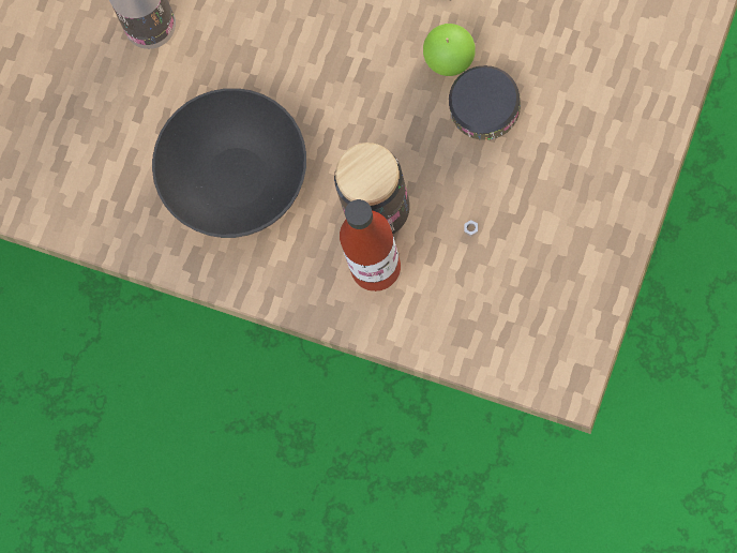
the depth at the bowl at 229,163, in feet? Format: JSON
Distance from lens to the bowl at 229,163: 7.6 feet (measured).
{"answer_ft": 7.6}
